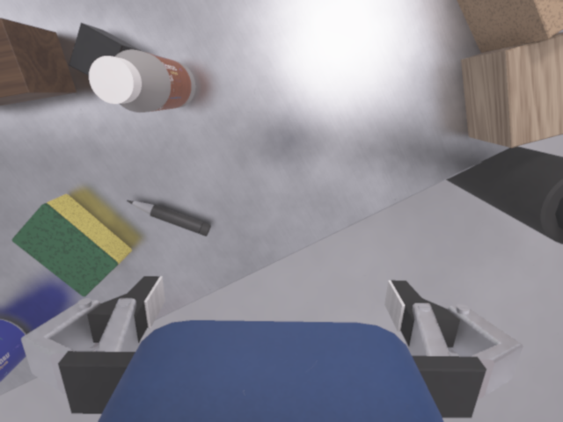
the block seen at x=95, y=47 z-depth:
29.6 cm
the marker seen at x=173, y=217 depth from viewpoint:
37.6 cm
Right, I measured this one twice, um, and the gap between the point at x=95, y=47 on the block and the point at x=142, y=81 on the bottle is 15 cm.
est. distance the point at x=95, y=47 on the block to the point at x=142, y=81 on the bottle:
15 cm
